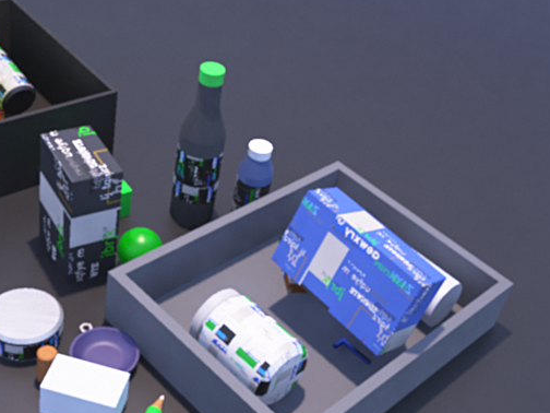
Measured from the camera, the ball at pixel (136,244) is 1.087 metres away.
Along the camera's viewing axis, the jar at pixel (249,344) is 0.957 metres out.
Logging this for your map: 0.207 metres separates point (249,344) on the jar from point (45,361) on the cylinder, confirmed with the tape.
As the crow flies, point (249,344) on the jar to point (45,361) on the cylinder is 0.207 metres.
